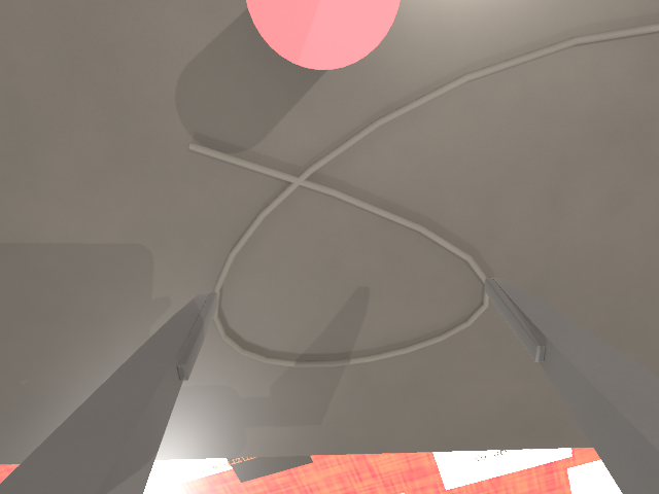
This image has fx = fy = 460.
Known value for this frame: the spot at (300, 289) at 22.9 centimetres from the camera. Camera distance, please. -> 22.9 centimetres
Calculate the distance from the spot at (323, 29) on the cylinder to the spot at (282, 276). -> 13.7 centimetres
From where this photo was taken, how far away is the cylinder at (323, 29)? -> 10.7 centimetres
